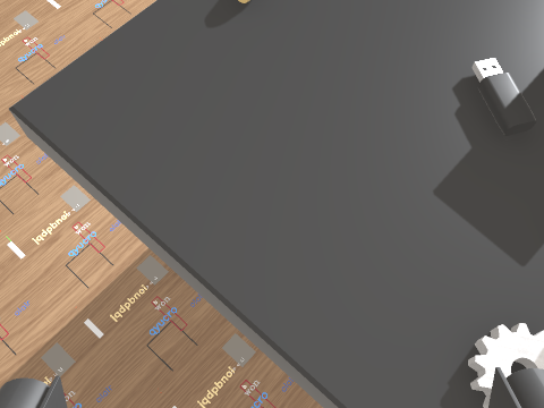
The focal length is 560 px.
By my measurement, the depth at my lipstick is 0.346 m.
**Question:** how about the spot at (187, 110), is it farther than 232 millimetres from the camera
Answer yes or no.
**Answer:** yes

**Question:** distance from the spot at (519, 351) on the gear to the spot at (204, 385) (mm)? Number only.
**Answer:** 860

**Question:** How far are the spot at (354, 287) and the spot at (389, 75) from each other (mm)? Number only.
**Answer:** 119

